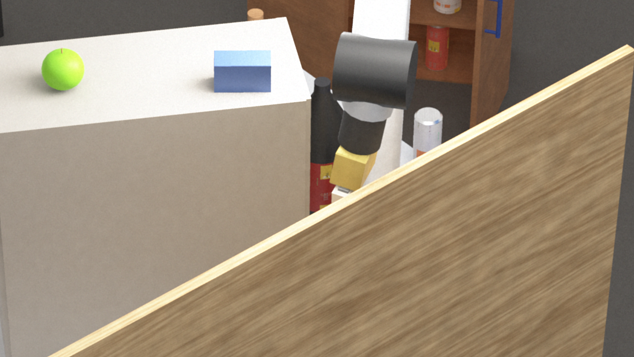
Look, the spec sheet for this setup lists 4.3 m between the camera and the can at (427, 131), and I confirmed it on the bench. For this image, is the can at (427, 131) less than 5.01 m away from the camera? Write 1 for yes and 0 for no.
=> 1
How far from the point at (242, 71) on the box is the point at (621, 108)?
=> 0.58 m
